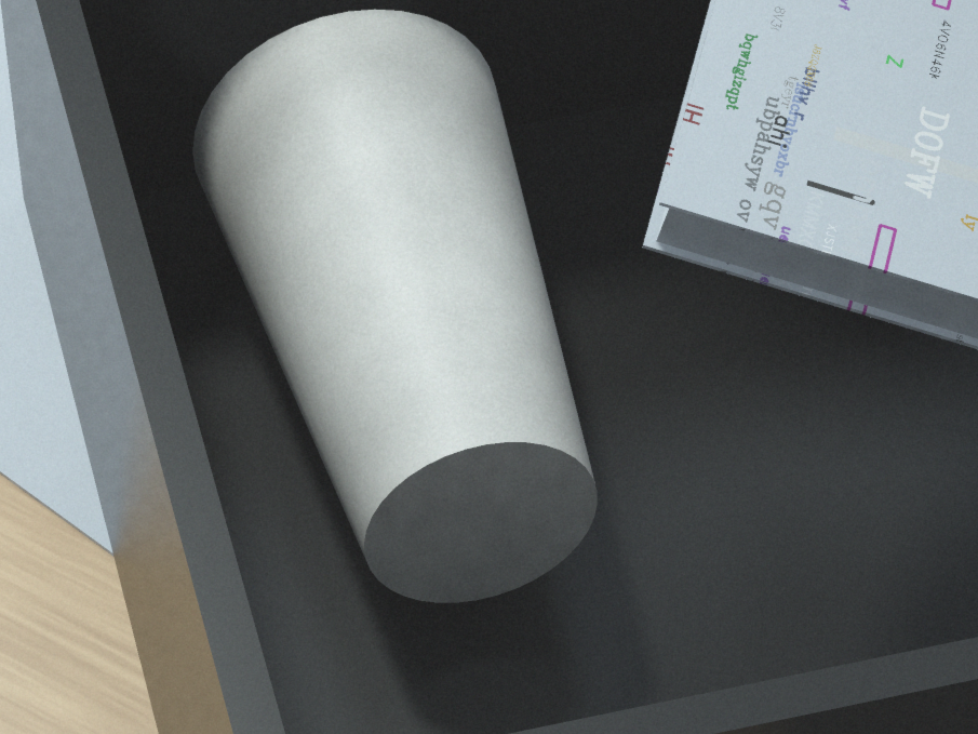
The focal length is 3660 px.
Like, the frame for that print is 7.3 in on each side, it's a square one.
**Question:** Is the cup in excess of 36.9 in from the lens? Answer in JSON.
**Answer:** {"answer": false}

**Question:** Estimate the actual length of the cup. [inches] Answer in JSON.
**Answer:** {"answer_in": 4.9}

